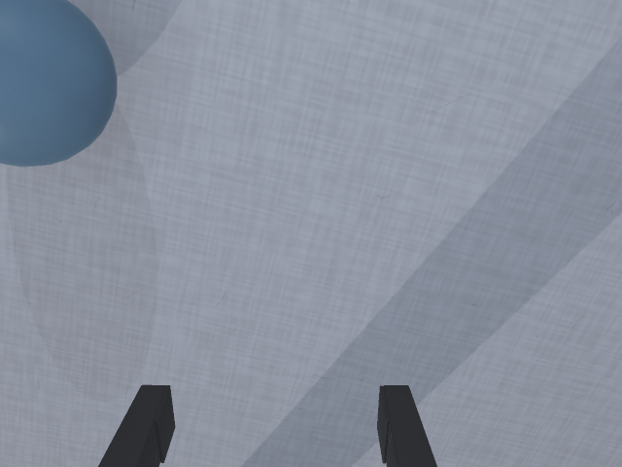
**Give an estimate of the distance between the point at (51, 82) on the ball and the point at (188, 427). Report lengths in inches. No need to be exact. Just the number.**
9

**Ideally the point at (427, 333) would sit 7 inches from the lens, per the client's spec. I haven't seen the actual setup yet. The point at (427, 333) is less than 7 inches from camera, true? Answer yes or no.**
no

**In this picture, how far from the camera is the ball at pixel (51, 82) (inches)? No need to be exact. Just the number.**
7

